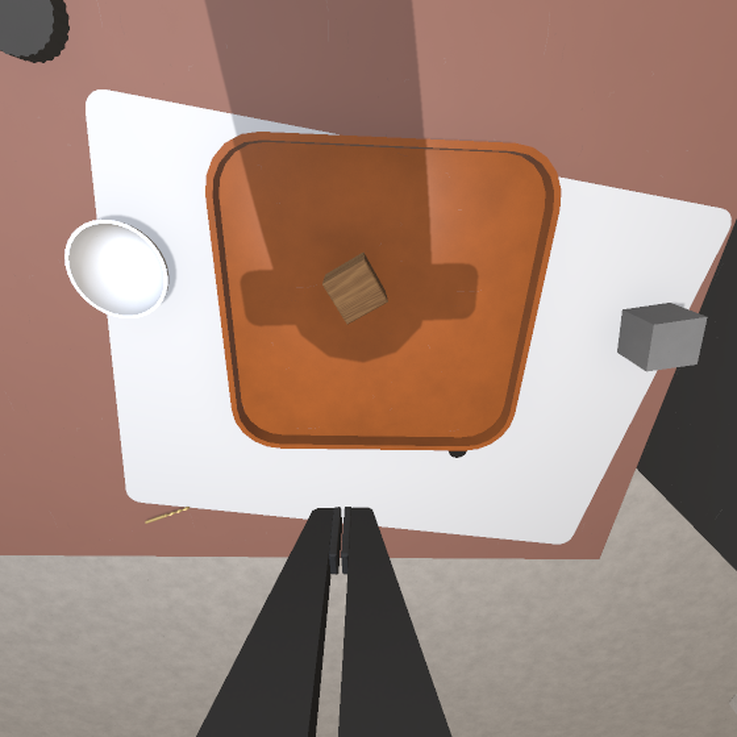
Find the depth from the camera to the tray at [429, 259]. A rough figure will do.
37 cm or so.
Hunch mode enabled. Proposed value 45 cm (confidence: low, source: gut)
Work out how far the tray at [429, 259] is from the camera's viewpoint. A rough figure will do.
Somewhere near 37 cm.
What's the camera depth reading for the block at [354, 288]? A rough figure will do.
33 cm or so.
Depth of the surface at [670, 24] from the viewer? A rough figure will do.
Approximately 30 cm.
